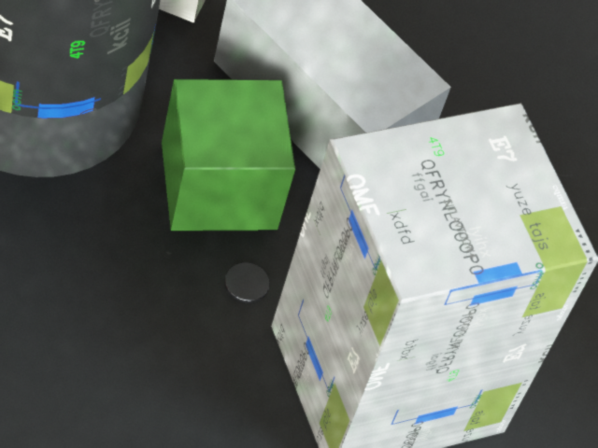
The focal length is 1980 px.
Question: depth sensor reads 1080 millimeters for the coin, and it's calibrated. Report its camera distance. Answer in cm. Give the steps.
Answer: Depth = 108.0 cm (given)
So the depth is 108.0 cm.
